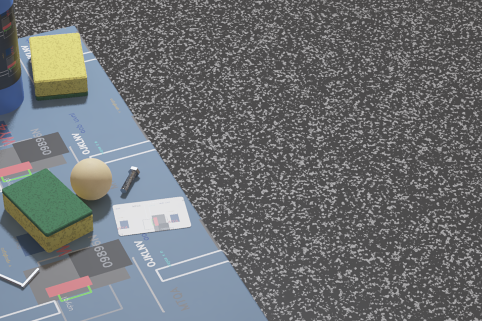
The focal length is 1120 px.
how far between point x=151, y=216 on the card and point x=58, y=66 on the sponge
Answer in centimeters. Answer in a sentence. It's about 29 centimeters.
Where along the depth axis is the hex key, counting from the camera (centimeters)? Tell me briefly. Looks like 125 centimeters.
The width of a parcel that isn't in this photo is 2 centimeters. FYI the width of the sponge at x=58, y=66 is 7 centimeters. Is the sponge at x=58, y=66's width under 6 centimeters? Nope
